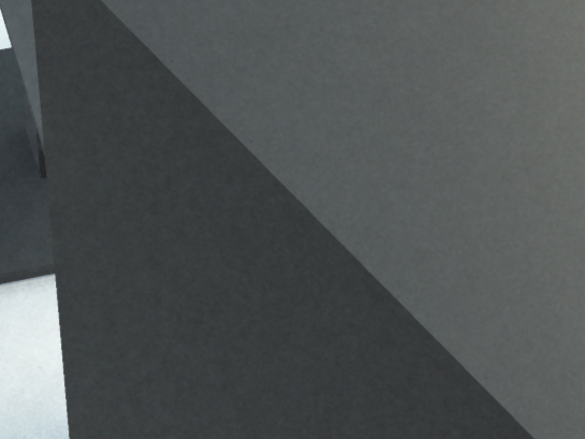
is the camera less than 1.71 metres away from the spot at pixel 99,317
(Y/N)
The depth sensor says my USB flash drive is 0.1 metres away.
Y
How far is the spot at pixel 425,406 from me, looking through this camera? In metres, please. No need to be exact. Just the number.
1.15
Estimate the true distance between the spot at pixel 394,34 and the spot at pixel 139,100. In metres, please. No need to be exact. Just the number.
0.13
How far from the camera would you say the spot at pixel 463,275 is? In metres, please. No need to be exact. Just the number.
1.13
